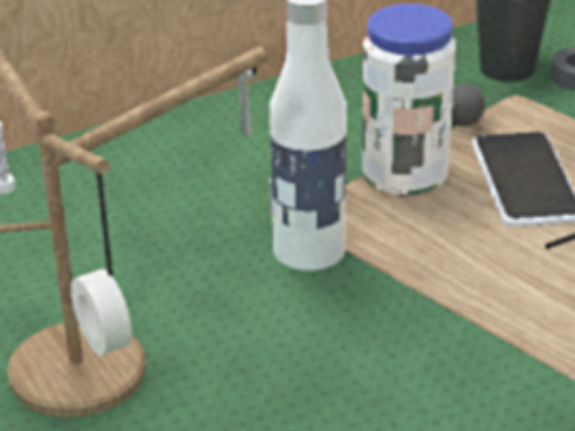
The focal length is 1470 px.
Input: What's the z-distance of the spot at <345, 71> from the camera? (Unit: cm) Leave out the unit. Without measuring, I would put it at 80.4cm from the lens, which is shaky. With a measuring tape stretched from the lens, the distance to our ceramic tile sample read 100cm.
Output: 150.8
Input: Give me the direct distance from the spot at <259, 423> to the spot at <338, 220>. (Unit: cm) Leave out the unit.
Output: 21.4
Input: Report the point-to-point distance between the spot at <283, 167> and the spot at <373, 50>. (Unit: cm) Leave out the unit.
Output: 14.6
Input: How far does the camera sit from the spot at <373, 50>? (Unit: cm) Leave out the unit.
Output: 124.7
